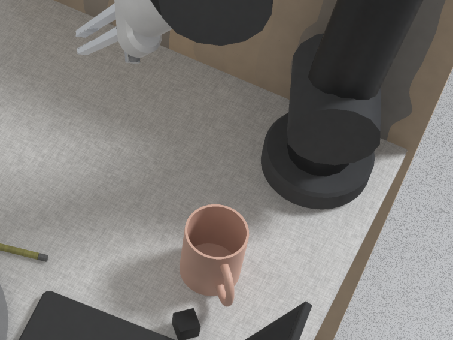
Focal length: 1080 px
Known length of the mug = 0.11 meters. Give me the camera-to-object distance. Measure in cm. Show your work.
True size = 11.0 cm, as given
Opposite edges: (201, 294), (223, 205)
Size in the image = sqrt((223 - 201)^2 + (294 - 205)^2) = 92 px
Distance = focal length * true size / size in the image = 1080 * 11.0 / 92 = 129.1 cm
